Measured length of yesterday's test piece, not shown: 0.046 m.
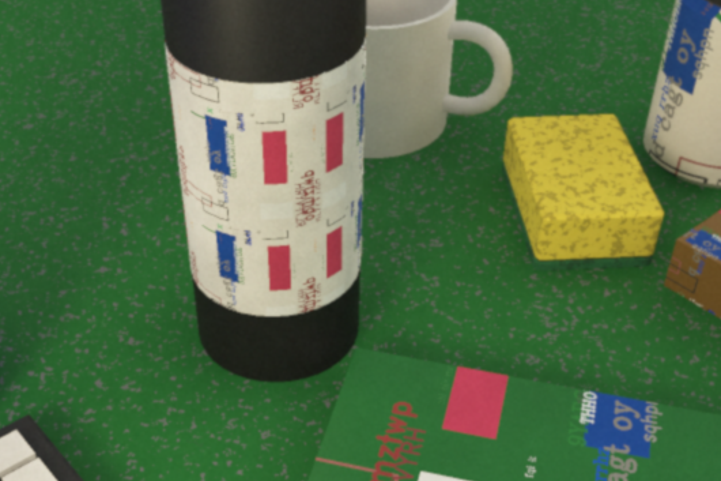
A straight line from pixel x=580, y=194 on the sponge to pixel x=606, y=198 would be 0.012 m long.
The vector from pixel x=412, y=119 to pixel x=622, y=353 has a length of 0.189 m.
